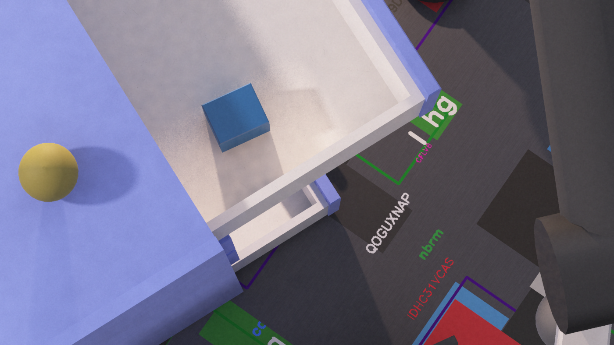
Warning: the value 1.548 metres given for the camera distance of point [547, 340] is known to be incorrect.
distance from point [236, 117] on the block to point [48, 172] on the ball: 0.175 metres.
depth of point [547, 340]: 1.364 metres.
